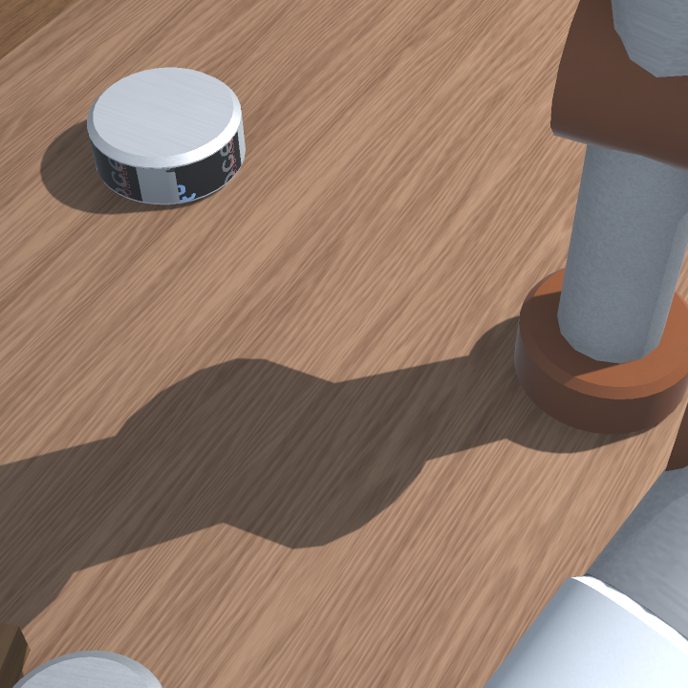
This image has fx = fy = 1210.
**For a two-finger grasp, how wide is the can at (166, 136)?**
8.2 centimeters.

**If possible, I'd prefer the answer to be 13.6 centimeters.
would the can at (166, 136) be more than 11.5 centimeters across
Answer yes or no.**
No.

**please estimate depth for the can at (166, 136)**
65.3 centimeters.

